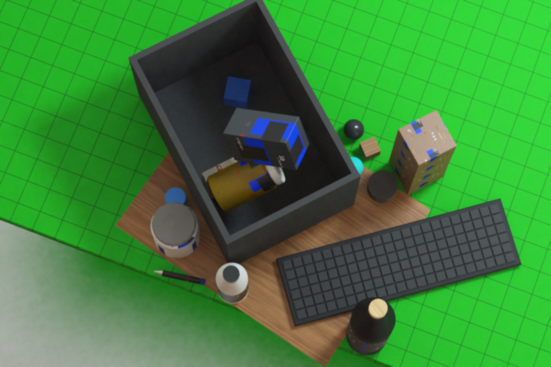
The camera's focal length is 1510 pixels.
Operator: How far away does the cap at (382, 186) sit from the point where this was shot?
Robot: 2.8 m
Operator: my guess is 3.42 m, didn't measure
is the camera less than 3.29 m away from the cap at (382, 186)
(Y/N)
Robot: Y
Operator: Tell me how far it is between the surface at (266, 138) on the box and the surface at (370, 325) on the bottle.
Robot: 0.36 m
